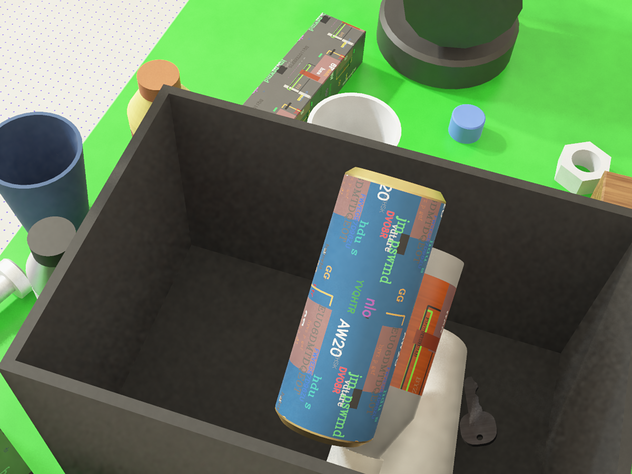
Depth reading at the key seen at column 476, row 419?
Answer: around 524 millimetres
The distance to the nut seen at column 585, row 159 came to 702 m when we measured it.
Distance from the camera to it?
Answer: 702 m can't be right. It looks like about 702 millimetres.
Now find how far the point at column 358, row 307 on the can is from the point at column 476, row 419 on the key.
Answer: around 169 millimetres
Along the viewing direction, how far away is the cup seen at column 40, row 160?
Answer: around 633 millimetres
